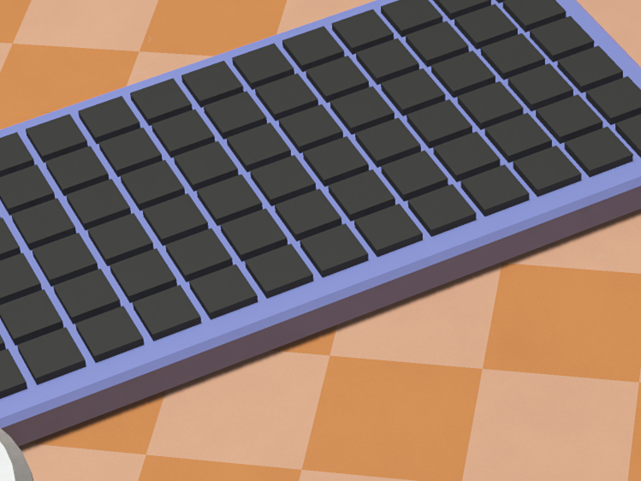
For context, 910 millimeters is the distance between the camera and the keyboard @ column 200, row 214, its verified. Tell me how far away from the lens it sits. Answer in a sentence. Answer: Relative to the camera, the keyboard @ column 200, row 214 sits at a depth of 910 millimeters.
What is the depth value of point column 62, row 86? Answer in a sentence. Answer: Point column 62, row 86 sits 1005 millimeters from the camera.
